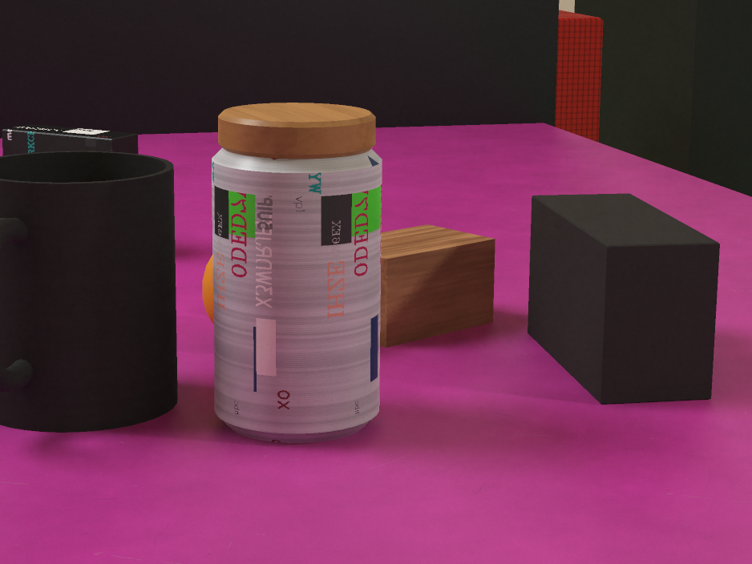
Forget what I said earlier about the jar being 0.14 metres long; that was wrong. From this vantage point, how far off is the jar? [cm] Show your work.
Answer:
Real span ≈ 14.4 cm
Edge pixels: (297, 102), (297, 442)
Span in pixels = 442 - 102 = 340 px
Focal length ≈ 1720 px
Depth = focal length × real span / span in pixels = 1720 × 14.4 / 340 = 72.8 cm
